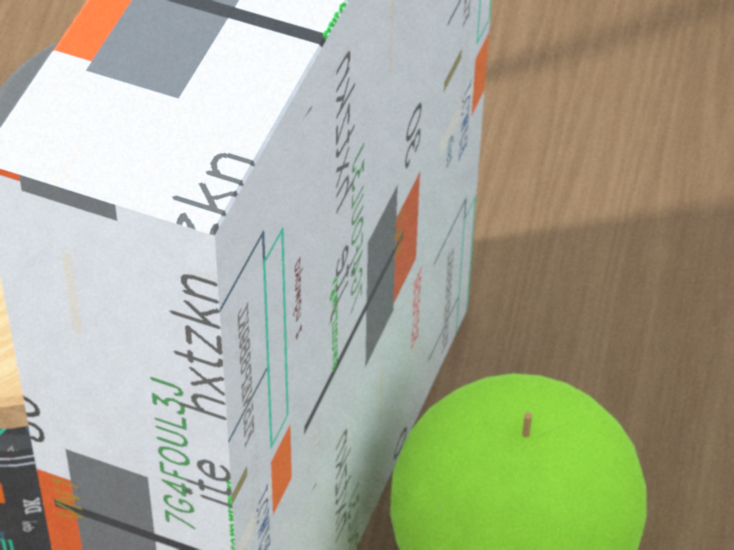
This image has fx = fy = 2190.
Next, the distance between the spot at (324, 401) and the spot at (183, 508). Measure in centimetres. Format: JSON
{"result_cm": 6.9}
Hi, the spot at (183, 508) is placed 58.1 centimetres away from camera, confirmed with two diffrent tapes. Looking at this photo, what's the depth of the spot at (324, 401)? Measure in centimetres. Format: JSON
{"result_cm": 63.5}
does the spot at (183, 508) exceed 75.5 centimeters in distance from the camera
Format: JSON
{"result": false}
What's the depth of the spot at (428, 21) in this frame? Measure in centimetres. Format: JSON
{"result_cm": 61.6}
